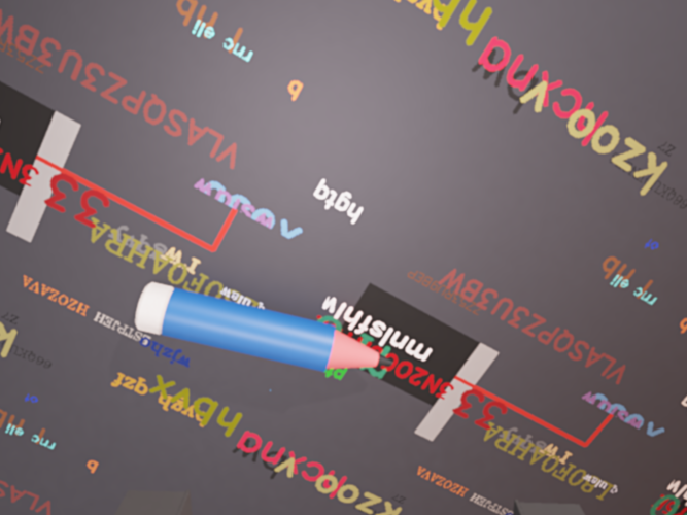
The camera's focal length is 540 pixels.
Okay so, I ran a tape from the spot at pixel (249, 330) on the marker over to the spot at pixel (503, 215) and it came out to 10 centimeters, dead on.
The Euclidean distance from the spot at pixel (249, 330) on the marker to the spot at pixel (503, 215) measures 10 centimeters.
